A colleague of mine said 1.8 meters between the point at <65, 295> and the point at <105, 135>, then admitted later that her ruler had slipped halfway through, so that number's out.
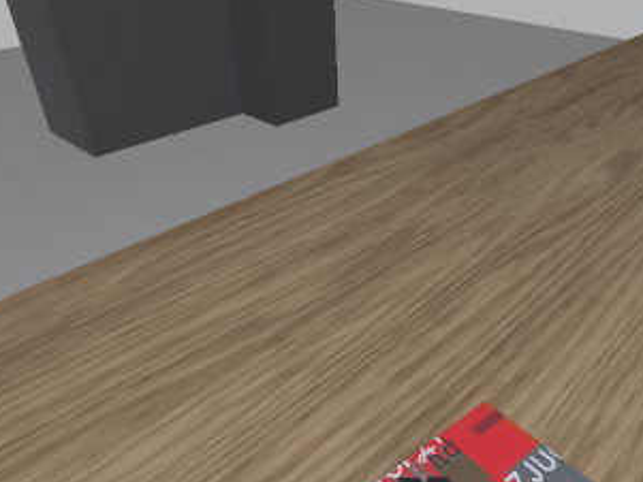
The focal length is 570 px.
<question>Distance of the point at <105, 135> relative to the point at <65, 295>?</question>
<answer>Roughly 2.247 meters.</answer>
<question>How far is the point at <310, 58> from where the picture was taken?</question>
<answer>Roughly 2.768 meters.</answer>
